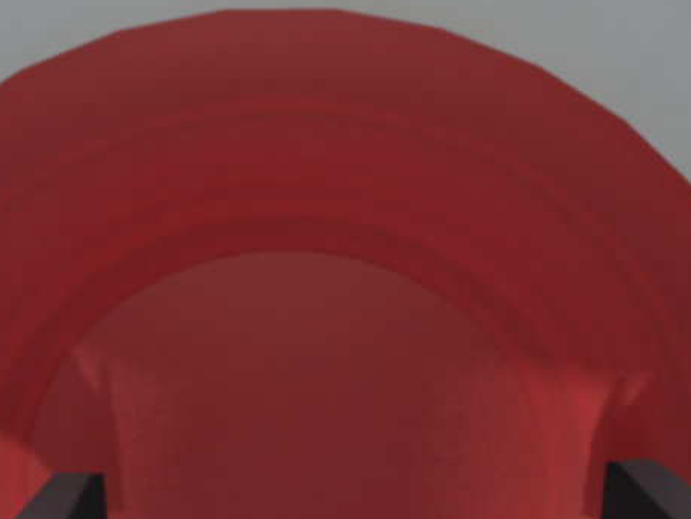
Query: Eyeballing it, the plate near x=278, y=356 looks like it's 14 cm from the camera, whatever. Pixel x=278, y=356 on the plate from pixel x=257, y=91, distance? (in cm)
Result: 5 cm
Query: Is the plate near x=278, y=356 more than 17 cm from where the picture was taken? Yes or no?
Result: No
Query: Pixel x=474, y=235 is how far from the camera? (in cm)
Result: 11 cm
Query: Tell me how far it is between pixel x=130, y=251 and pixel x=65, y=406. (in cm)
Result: 3 cm
